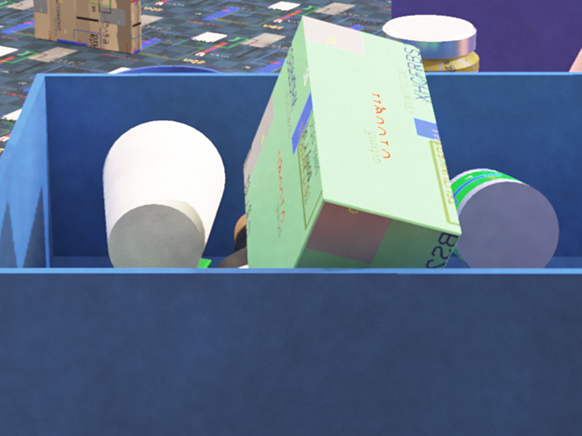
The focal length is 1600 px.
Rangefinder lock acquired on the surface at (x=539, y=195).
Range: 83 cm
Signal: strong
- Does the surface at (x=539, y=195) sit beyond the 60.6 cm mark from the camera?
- Yes
